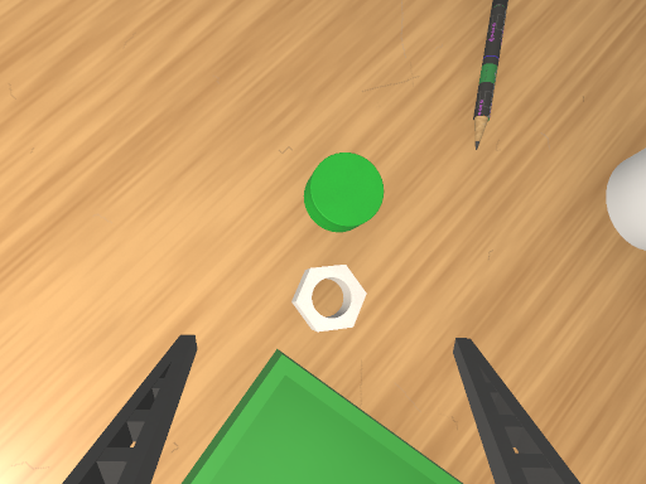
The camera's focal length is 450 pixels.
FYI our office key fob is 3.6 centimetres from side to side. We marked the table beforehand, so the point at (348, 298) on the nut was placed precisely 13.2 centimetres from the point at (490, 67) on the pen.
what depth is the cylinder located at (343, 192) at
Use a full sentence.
The cylinder located at (343, 192) sits 18.2 centimetres from the camera.
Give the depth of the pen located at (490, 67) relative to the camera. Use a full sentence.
The camera is separated from the pen located at (490, 67) by 21.6 centimetres.
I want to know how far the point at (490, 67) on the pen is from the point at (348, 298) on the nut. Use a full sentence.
Between the point at (490, 67) on the pen and the point at (348, 298) on the nut, the distance is 13.2 centimetres.
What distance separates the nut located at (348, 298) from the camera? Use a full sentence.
The scene depth at the nut located at (348, 298) is 18.6 centimetres.
